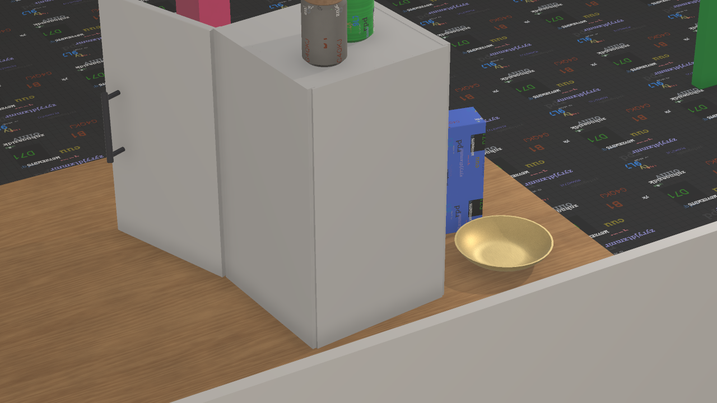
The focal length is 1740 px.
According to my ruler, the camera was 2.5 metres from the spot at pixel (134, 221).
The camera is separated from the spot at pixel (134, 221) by 2.5 metres.
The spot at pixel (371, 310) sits 2.31 metres from the camera.
